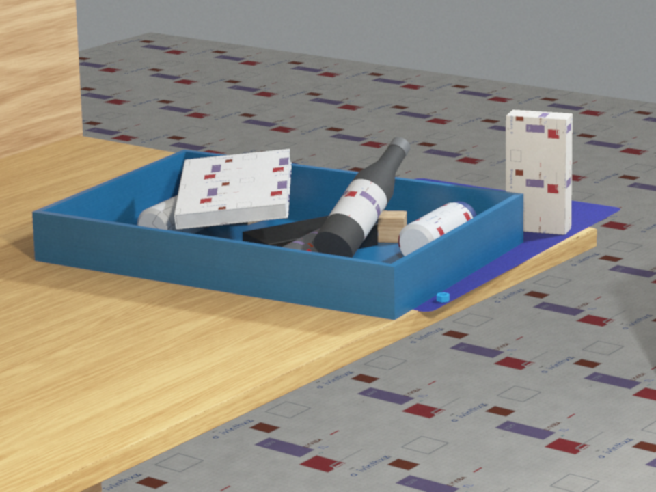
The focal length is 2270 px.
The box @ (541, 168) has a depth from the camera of 3.38 metres.
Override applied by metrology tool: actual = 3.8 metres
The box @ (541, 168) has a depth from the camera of 3.8 metres.
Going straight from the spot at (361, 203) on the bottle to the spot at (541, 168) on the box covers 0.37 metres.
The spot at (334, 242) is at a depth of 3.57 metres.
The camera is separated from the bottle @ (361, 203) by 3.6 metres.
